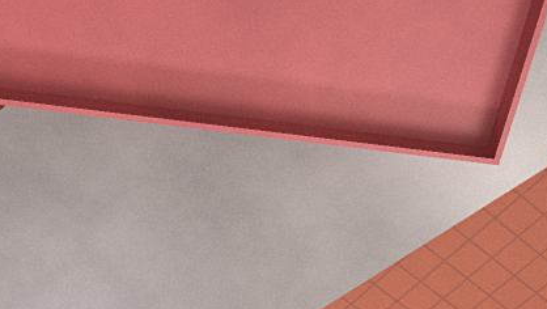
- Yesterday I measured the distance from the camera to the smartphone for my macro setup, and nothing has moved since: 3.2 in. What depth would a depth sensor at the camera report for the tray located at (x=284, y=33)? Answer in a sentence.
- The distance from the camera to the tray located at (x=284, y=33) is 15 in.
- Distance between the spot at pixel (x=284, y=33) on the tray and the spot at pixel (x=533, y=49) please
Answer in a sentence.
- A straight line from the spot at pixel (x=284, y=33) on the tray to the spot at pixel (x=533, y=49) would be 4.5 in long.
